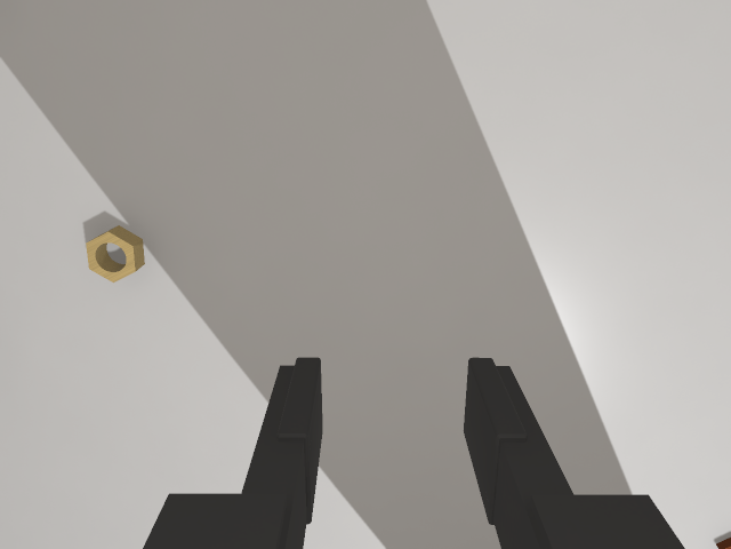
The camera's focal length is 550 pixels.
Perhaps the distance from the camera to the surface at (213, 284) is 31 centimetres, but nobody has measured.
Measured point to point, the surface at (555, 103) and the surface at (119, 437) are 24.8 centimetres apart.
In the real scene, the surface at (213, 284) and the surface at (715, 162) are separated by 21.2 centimetres, point to point.
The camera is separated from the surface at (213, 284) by 24 centimetres.
